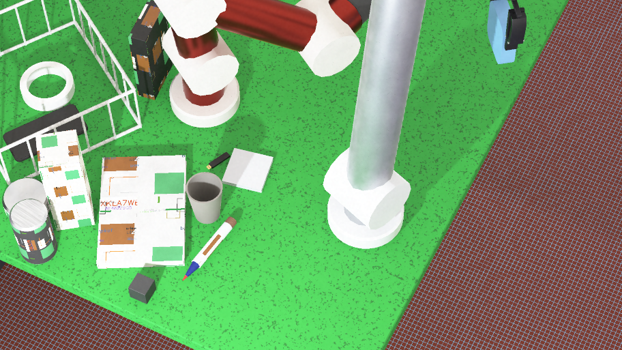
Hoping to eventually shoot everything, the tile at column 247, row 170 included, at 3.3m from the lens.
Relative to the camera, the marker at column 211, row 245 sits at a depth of 2.6m.
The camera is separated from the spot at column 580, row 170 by 3.7m.
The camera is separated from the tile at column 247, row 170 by 2.7m.
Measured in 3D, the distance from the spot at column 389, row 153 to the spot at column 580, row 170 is 1.4m.
